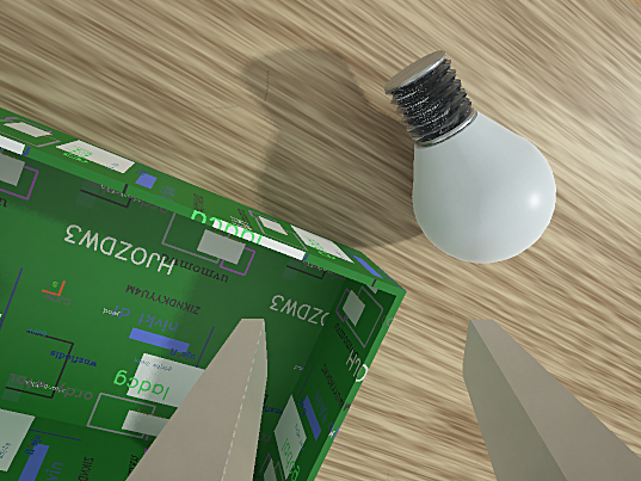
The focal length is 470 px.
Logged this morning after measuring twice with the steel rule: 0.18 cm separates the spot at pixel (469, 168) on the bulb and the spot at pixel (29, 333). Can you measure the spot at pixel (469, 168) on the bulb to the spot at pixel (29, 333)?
That 0.18 cm doesn't fit this picture. I'd estimate 0.18 meters.
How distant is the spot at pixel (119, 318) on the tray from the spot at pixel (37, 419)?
~0.053 meters
